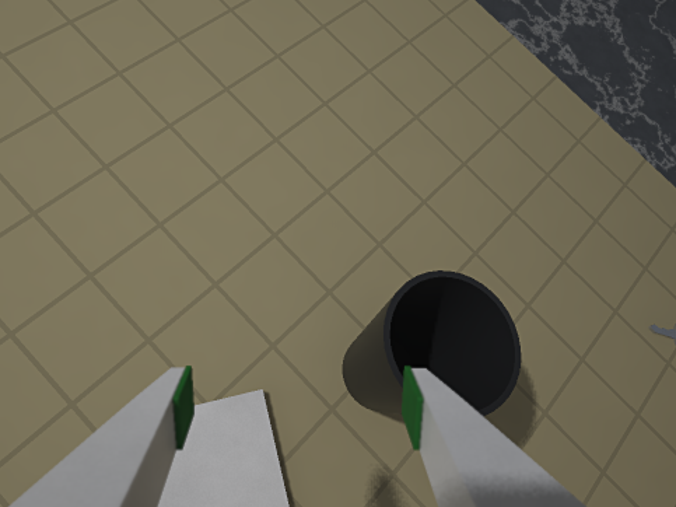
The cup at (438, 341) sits 11.5 inches from the camera.
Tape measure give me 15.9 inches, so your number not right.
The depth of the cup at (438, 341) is 15.9 inches.
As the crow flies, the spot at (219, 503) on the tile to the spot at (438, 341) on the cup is 7.7 inches.
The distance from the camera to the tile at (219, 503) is 14 inches.
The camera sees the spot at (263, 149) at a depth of 18.8 inches.
